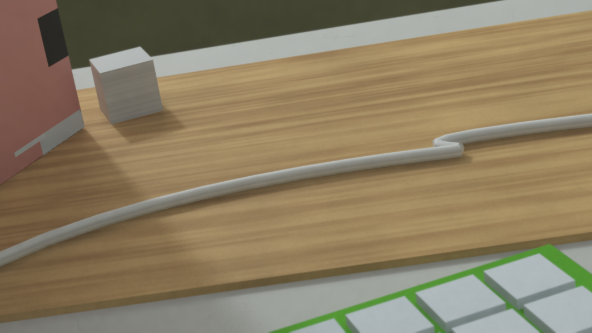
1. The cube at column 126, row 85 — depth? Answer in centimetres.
46.6 cm
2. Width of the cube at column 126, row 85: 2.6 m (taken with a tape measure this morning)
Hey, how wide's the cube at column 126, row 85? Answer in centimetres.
I think there's been a mix-up: it looks like 2.6 cm, not 2.6 m.
